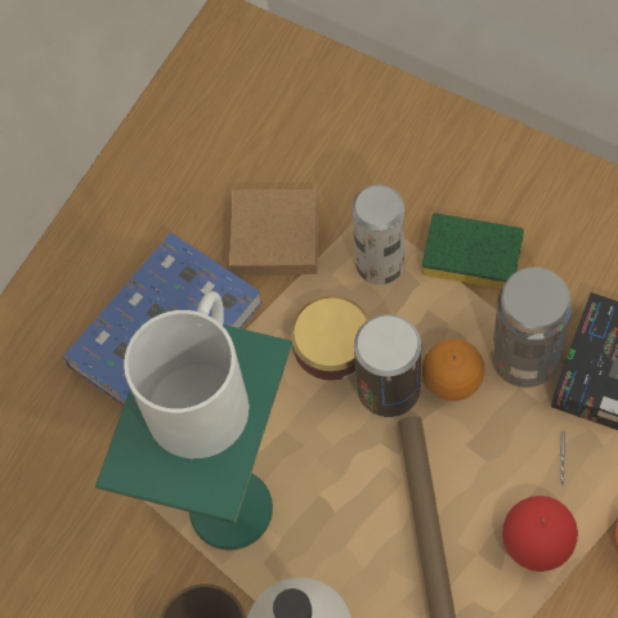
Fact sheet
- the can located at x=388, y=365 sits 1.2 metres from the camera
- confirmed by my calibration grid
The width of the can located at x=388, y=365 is 0.05 metres.
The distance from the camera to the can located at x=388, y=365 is 1.2 metres.
